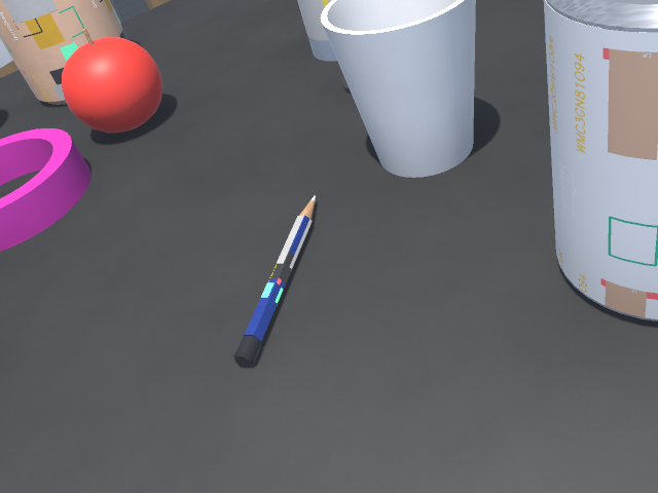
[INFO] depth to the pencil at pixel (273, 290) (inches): 11
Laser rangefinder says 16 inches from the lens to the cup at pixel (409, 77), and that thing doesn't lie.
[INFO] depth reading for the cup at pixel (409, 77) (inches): 16
